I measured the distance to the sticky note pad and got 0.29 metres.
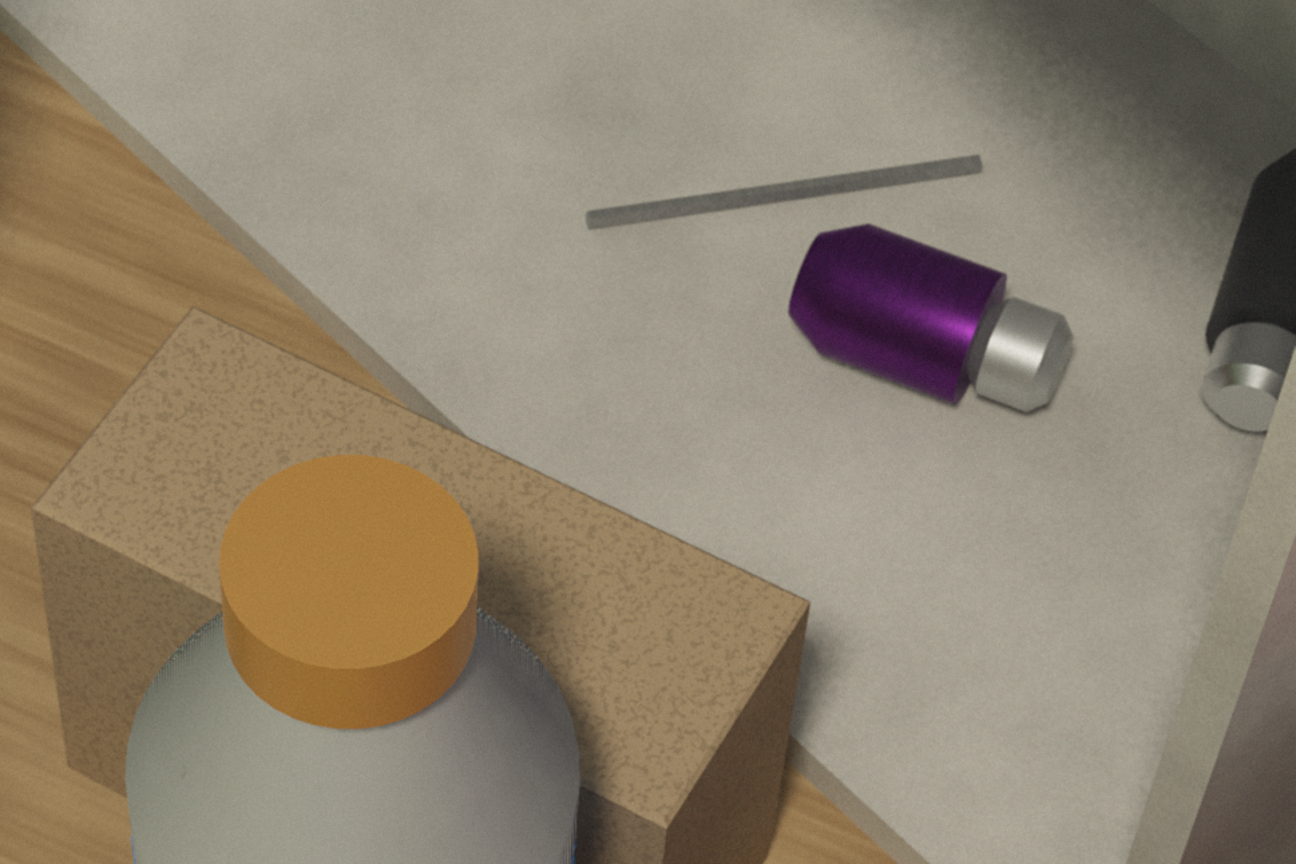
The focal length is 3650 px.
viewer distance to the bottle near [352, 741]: 0.429 metres
